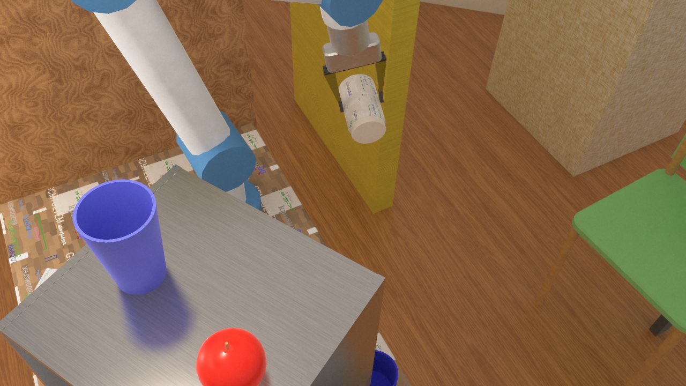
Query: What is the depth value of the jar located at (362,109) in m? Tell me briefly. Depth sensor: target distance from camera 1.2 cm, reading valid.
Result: 1.2 cm can't be right. It looks like about 1.218 m.
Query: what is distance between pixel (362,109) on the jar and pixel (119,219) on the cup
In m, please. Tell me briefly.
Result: Close to 0.686 m.
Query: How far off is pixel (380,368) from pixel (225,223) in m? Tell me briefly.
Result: Around 0.469 m.
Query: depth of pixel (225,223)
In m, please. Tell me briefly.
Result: 0.687 m, roughly.
